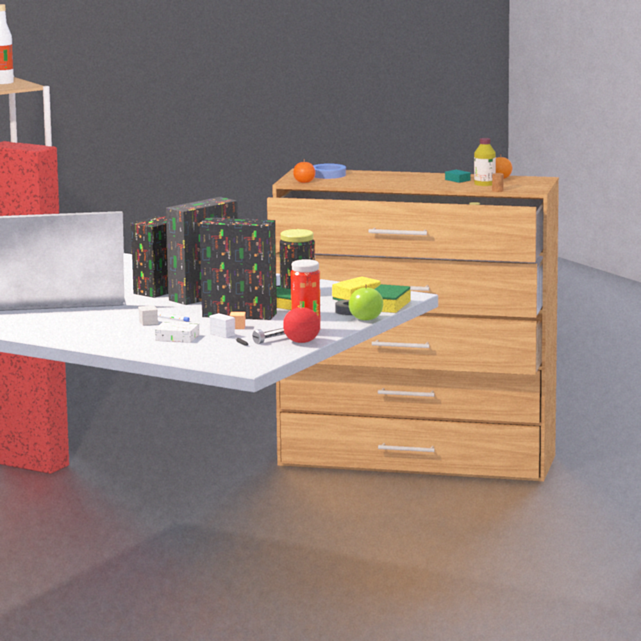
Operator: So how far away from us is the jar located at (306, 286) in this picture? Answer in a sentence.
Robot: It's about 5.37 m away.
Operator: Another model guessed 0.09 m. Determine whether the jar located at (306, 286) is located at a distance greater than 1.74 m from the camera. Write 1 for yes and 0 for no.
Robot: 1
